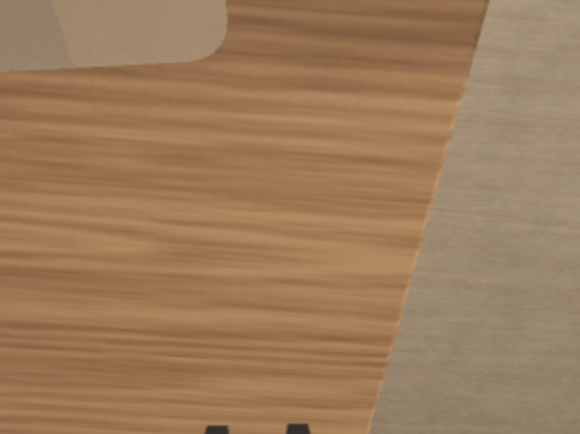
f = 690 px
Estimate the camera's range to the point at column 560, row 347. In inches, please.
61.4 inches.
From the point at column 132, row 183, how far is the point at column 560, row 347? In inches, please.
59.7 inches.
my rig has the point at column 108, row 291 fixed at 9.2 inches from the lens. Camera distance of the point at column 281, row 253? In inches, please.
8.8 inches.
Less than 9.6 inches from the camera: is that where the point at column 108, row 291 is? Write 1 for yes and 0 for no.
1
